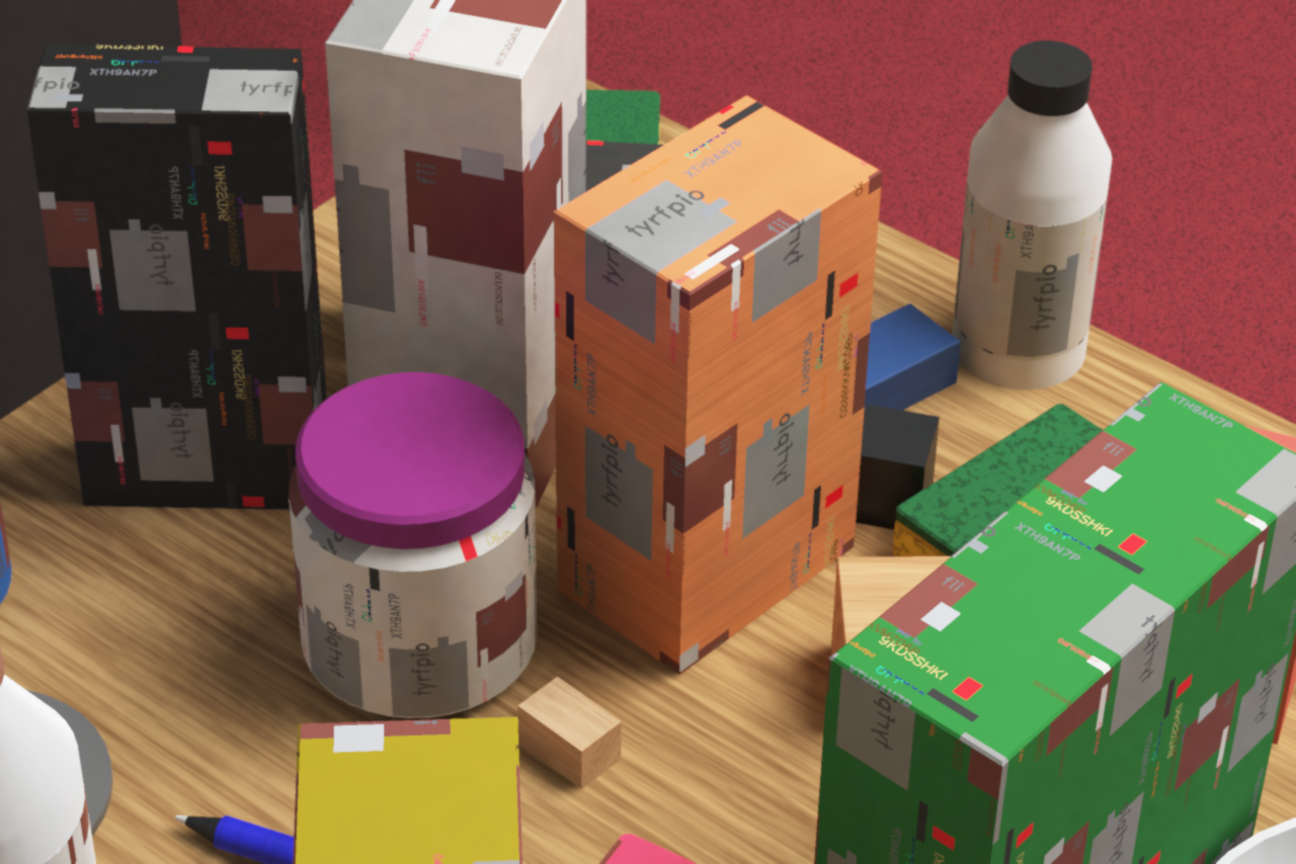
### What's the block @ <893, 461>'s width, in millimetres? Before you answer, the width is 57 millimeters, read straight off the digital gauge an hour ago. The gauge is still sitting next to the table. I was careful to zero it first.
57 millimeters.

